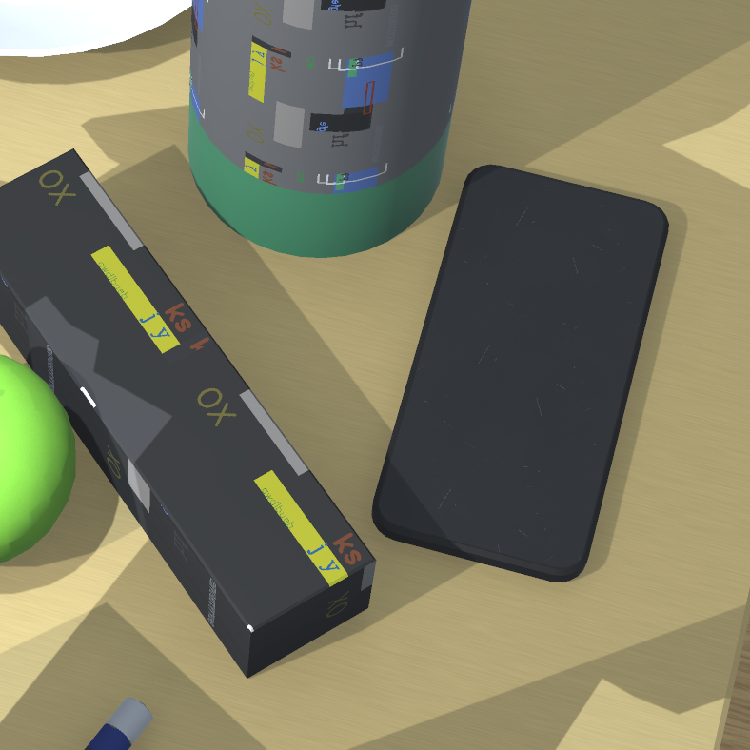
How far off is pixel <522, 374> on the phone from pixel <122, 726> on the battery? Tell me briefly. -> Around 18 centimeters, point to point.
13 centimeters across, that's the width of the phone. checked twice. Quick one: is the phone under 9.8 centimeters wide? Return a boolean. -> False
